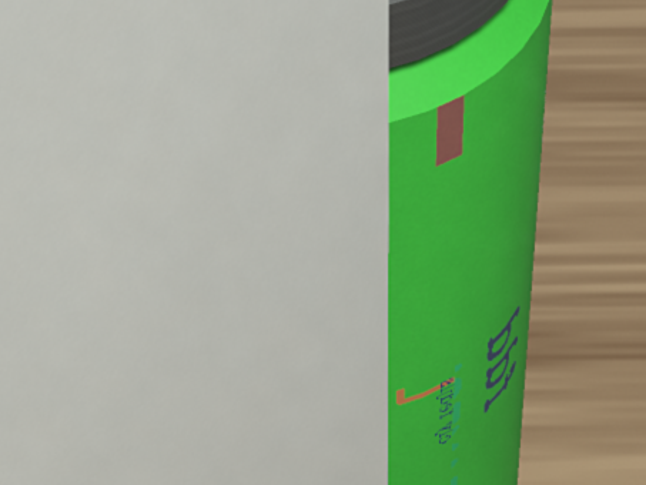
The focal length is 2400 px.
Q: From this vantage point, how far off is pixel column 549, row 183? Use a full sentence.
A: The camera sees pixel column 549, row 183 at a depth of 46.9 cm.
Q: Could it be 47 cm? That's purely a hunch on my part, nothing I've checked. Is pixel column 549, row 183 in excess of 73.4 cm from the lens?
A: no
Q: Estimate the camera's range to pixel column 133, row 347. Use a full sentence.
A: The scene depth at pixel column 133, row 347 is 24.4 cm.
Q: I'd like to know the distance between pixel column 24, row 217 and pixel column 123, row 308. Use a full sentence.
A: The vector from pixel column 24, row 217 to pixel column 123, row 308 has a length of 2.5 cm.
